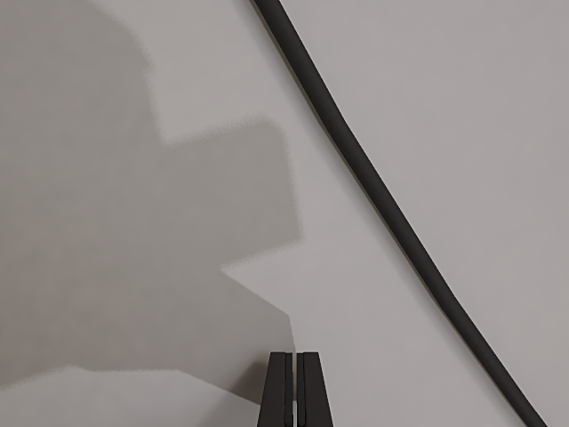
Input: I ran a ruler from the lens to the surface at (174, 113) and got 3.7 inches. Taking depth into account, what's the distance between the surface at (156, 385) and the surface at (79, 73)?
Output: 2.8 inches
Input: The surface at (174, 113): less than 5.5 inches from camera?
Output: yes
